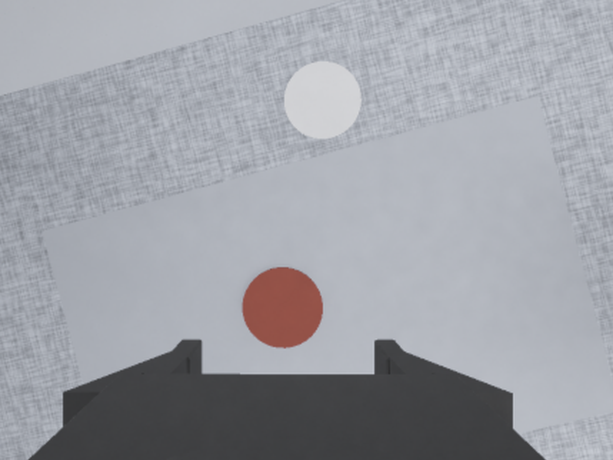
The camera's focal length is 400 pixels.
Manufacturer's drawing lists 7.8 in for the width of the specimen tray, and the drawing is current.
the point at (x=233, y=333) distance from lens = 17.9 in
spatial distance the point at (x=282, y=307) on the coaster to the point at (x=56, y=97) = 14 in
